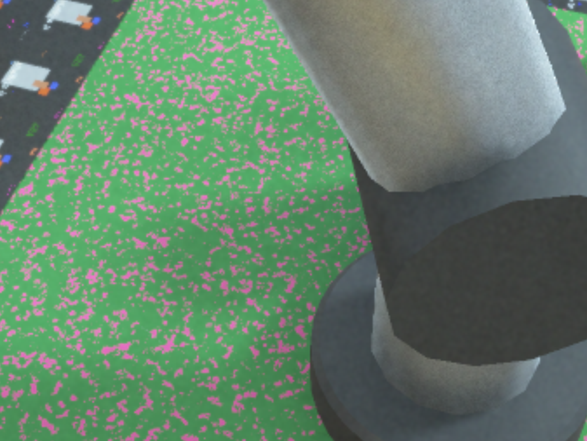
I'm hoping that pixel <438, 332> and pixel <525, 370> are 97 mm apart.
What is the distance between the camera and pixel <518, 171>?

approximately 450 mm

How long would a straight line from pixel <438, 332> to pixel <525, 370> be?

approximately 99 mm

